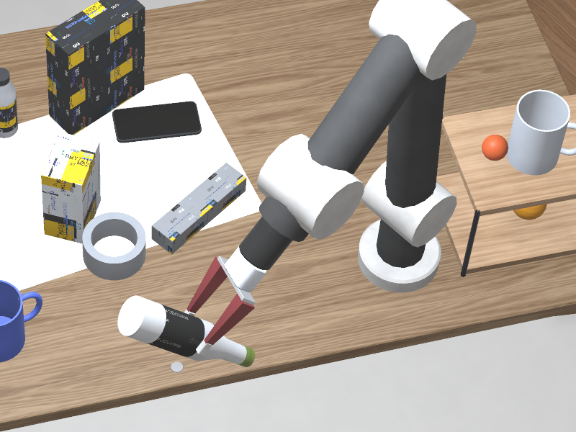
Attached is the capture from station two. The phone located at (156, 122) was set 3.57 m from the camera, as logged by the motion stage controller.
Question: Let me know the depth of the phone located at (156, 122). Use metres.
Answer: Along the camera's viewing axis, the phone located at (156, 122) is 3.57 m out.

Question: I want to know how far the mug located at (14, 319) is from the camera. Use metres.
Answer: The z-distance from the camera to the mug located at (14, 319) is 3.2 m.

